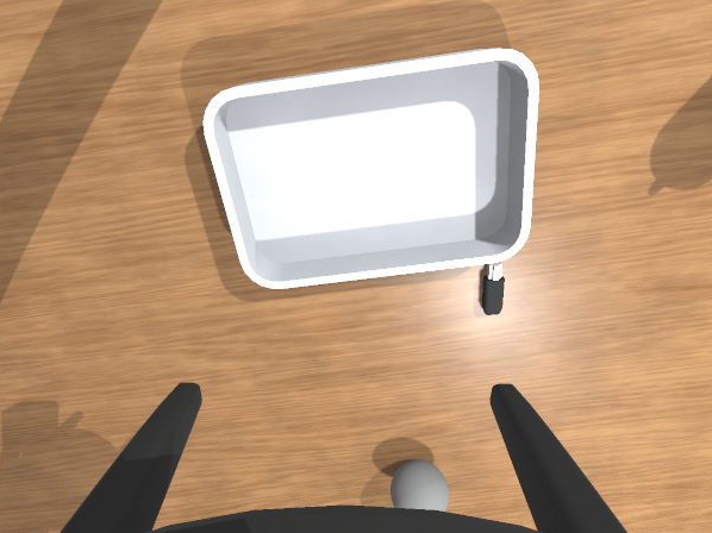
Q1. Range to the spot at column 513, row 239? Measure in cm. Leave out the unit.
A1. 34.6

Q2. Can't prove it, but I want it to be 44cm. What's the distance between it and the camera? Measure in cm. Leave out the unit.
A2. 34.6

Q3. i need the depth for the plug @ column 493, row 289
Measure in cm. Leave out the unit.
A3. 39.3

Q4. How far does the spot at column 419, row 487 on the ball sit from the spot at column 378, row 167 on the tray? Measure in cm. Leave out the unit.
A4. 34.6

